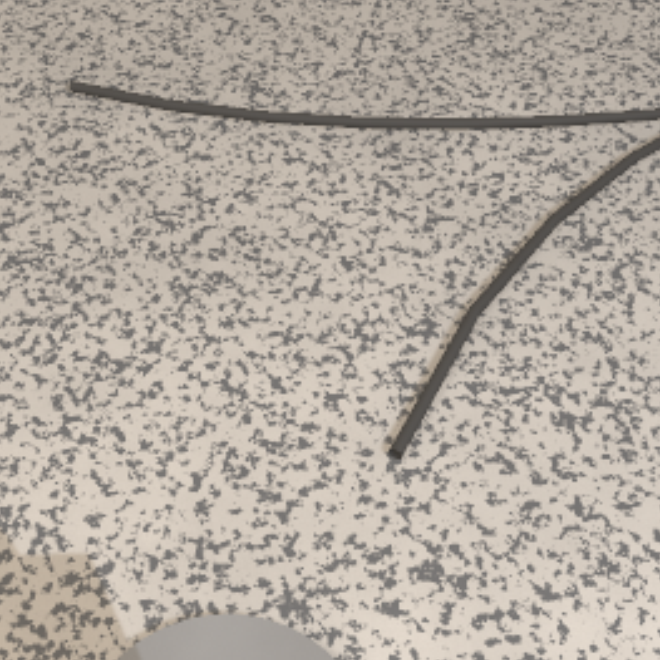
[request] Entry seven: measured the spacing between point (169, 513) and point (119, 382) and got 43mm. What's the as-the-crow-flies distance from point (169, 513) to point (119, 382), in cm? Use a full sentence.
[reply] The 3D distance between point (169, 513) and point (119, 382) comes to 4.3 cm.
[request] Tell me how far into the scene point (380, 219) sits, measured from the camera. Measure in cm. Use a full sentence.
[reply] Point (380, 219) sits 27.9 cm from the camera.
